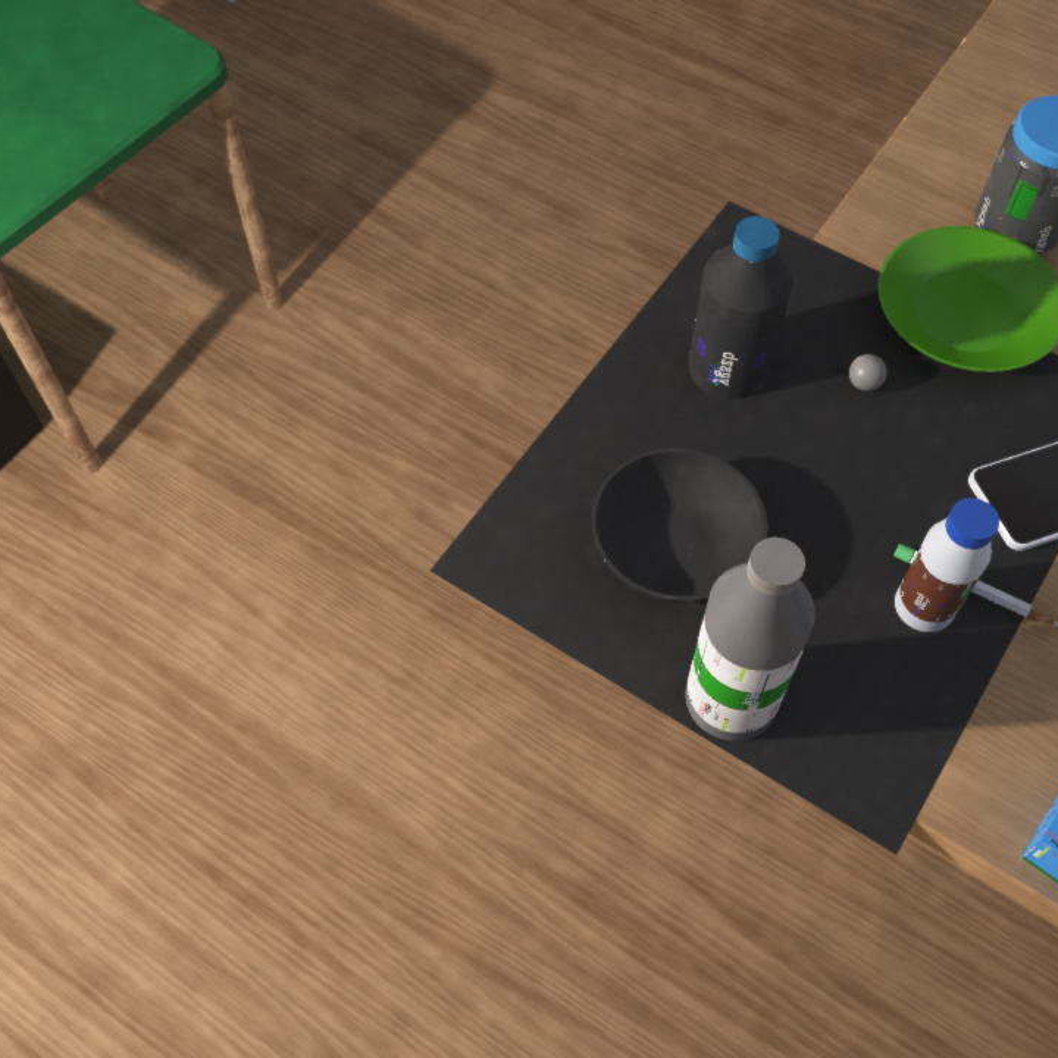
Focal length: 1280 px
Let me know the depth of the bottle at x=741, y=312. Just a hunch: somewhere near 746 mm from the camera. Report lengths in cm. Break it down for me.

Actual size: about 6.2 cm
Opposite edges: (700, 297), (784, 318)
Size in the image = sqrt((784 - 700)^2 + (318 - 297)^2) = 87 px
Depth = focal length * actual size / size in the image = 1280 * 6.2 / 87 = 91.2 cm
